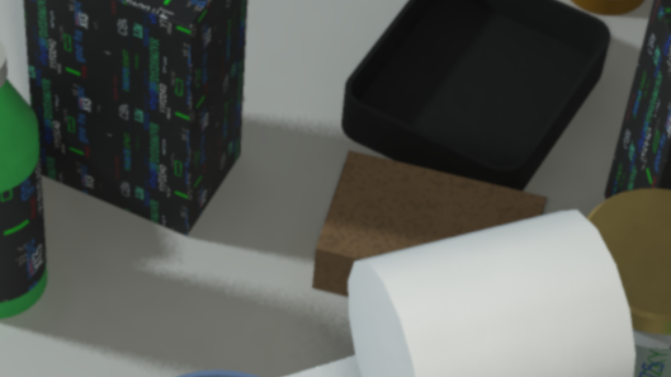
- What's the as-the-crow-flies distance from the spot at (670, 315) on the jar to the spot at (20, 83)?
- Estimated: 42.8 centimeters.
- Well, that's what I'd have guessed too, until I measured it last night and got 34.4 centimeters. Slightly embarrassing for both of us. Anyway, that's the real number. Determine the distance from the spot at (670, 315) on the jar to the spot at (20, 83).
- It's 34.4 centimeters.
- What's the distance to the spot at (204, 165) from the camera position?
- 99 centimeters from the camera.
